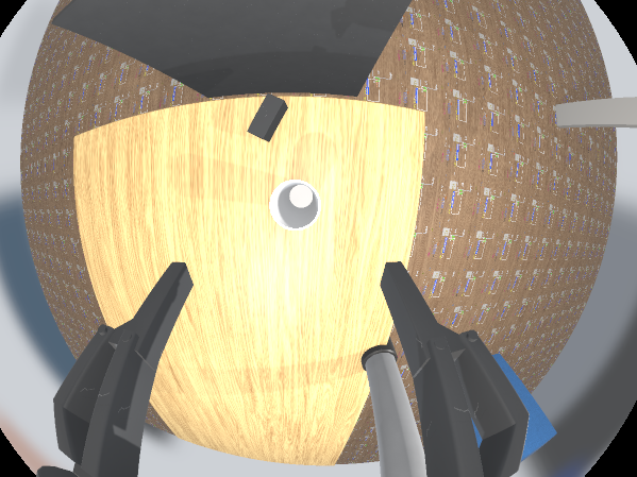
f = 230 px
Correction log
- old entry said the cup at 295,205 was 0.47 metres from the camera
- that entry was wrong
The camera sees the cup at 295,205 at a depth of 0.394 metres.
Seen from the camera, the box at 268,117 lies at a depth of 0.309 metres.
